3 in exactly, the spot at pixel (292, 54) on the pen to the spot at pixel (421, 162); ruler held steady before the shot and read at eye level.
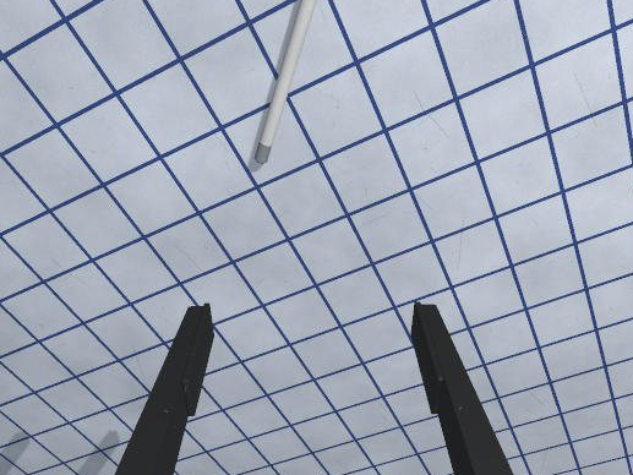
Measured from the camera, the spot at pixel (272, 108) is 8.1 in away.
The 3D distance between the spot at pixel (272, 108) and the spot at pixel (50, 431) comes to 10.7 in.
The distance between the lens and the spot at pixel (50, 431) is 12.9 in.
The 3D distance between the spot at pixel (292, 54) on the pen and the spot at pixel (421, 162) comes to 3 in.
